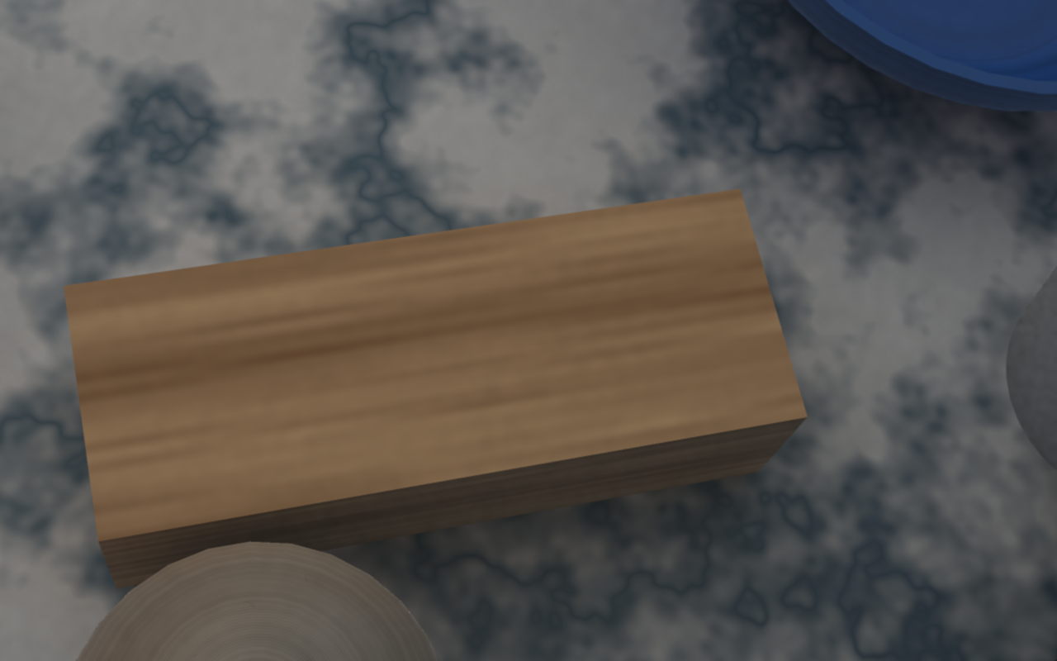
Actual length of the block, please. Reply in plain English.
The span of the block along its longest direction is 13.3 centimeters.
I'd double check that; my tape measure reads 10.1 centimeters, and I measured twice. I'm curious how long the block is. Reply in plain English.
The true length of the block, not its pixel size, is 10.1 centimeters.
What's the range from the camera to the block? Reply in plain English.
The distance from the camera to the block is 23.7 centimeters.
